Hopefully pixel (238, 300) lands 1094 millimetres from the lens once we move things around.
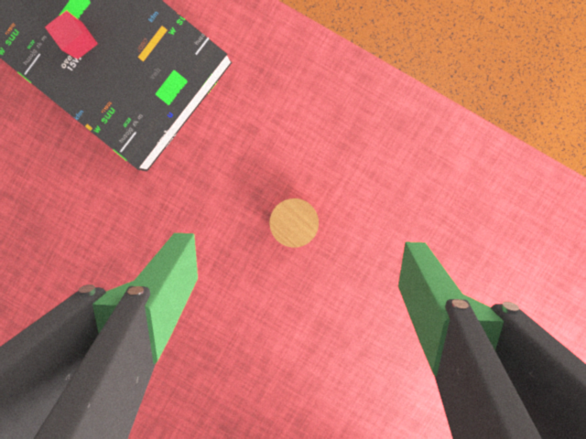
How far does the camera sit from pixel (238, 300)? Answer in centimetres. 47 centimeters.
